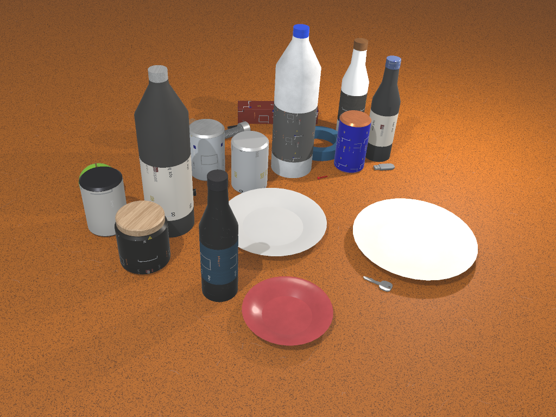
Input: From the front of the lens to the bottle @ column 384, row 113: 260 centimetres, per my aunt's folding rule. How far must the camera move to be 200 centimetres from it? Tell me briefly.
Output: Going by the figure you gave, it's 60 centimetres.
